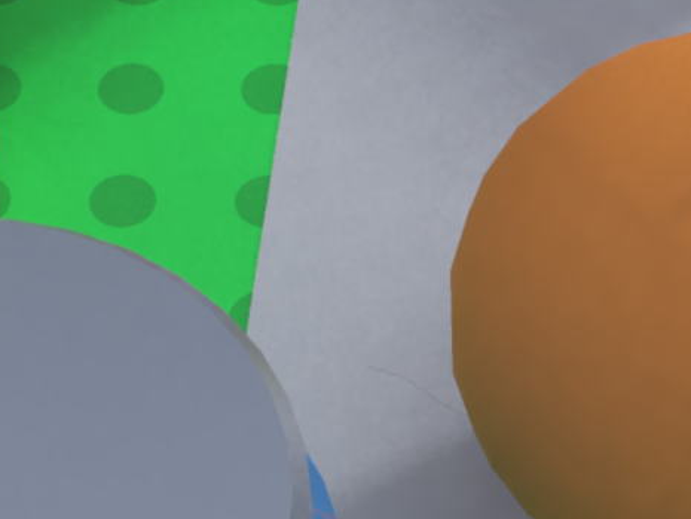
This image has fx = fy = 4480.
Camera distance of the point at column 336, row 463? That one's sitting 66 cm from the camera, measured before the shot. 66 cm
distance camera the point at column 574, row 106 61.4 cm
